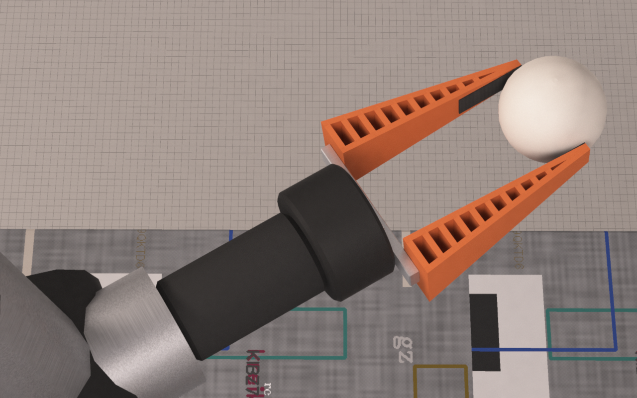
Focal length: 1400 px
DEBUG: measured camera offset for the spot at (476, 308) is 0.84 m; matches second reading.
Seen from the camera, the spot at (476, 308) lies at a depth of 0.84 m.
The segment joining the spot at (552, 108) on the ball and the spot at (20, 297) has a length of 0.25 m.
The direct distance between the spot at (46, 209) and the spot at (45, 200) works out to 0.01 m.
